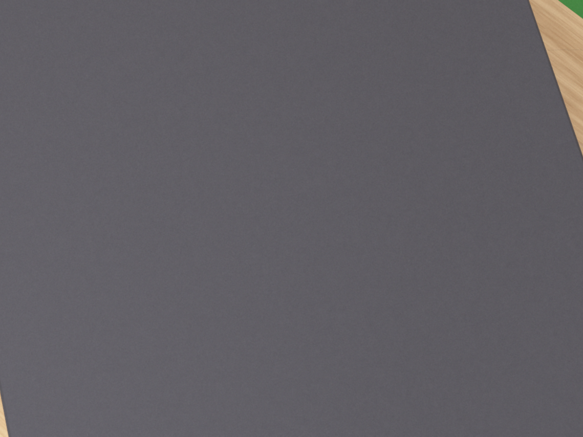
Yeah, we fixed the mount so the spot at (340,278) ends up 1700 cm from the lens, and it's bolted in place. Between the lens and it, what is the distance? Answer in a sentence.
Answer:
1700 cm can't be right. It looks like about 40 cm.
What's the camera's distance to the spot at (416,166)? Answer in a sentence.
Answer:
It's 41 cm away.
